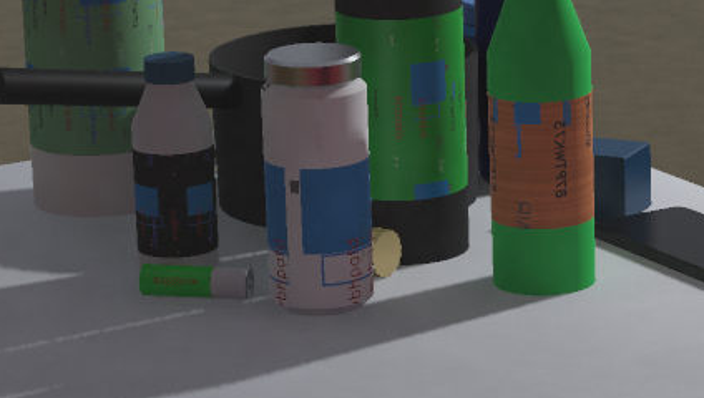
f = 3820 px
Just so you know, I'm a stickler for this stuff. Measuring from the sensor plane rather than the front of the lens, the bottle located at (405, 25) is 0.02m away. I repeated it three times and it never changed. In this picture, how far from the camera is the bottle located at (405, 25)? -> It looks closer to 2.24m, so I'd double-check that 0.02m.
